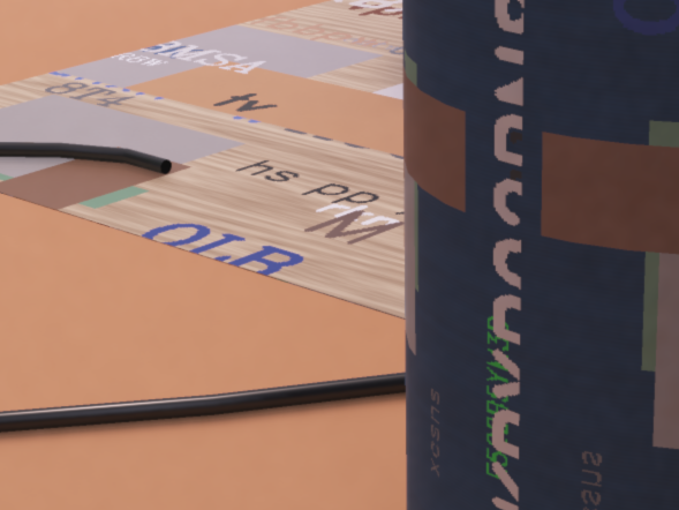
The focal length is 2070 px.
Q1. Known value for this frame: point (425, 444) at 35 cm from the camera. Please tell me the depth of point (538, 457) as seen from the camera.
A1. 32.5 cm

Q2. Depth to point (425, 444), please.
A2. 35 cm

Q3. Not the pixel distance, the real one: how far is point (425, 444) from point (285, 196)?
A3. 24.4 cm

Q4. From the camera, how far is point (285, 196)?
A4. 58.7 cm

